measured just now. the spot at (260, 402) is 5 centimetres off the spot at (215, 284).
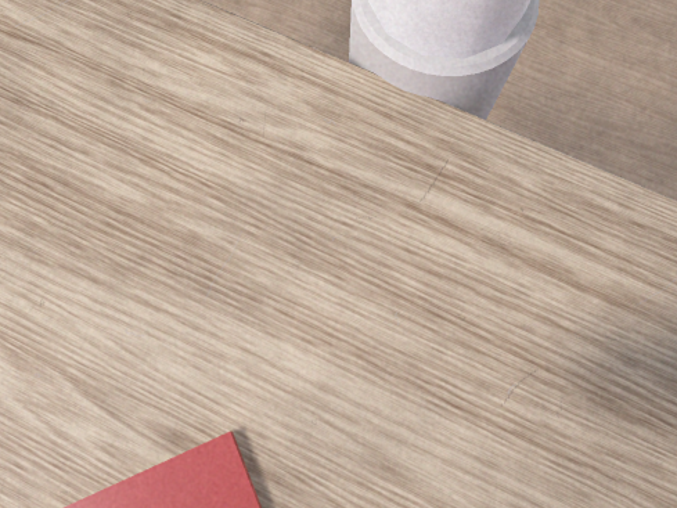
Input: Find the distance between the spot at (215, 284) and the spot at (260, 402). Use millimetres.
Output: 50 millimeters
